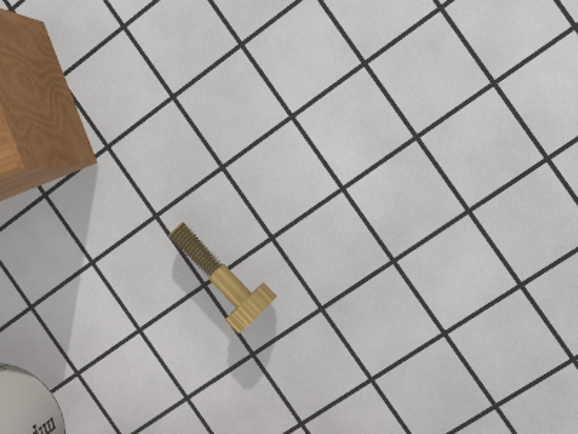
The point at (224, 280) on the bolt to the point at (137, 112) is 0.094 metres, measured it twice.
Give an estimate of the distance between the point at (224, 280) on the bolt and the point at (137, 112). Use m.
The stated value is 0.094 metres.
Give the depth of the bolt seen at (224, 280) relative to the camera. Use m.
The depth is 0.334 metres.
